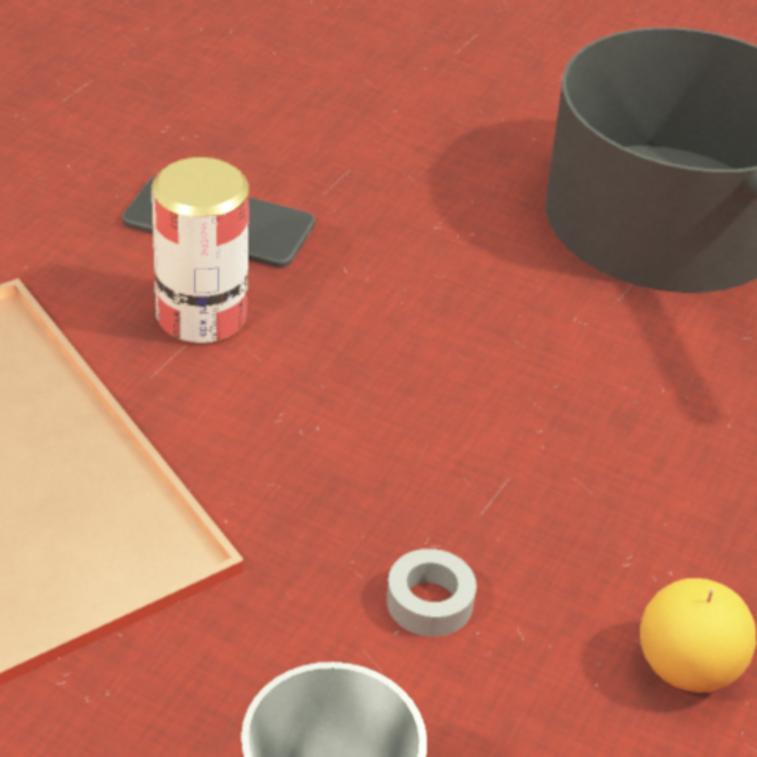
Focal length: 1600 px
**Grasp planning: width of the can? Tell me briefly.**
The span of the can from edge to edge is 6.3 centimetres.

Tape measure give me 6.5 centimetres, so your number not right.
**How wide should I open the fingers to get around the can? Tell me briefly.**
The width of the can is 6.5 centimetres.

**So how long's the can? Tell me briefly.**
The longest visible dimension of the can is 13.6 centimetres.

